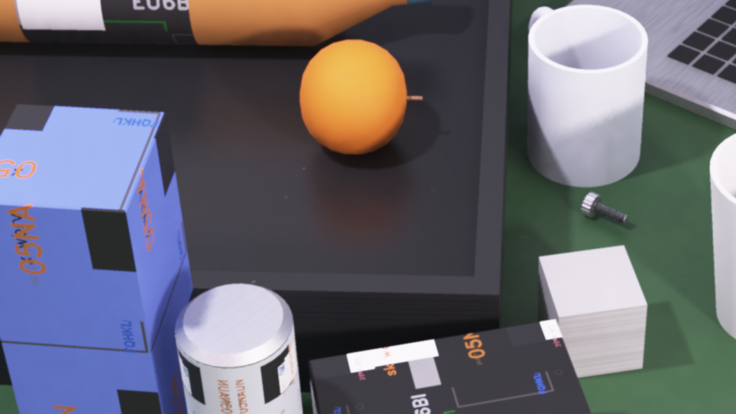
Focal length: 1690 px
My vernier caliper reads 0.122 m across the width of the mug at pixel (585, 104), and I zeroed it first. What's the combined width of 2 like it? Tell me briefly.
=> It works out to 0.244 m.
